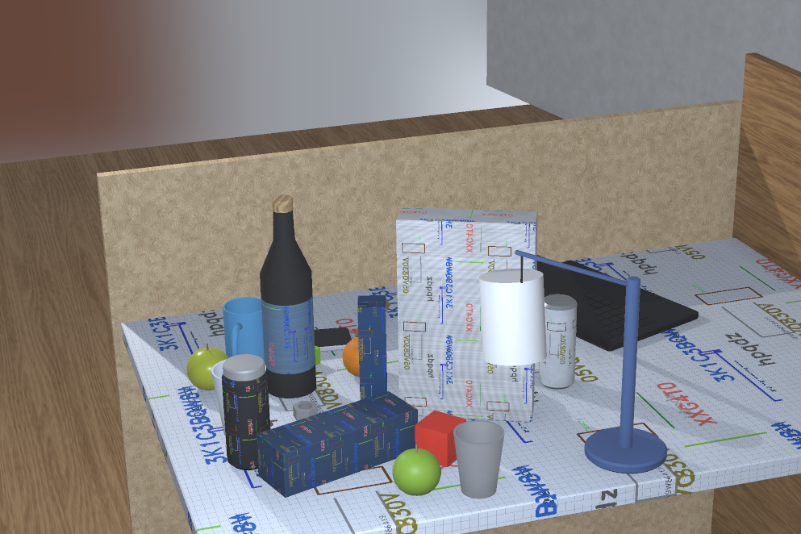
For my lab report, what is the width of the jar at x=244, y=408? 0.2 ft
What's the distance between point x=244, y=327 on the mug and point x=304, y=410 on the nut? 0.6 ft
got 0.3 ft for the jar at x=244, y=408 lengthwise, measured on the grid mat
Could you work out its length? 0.3 ft
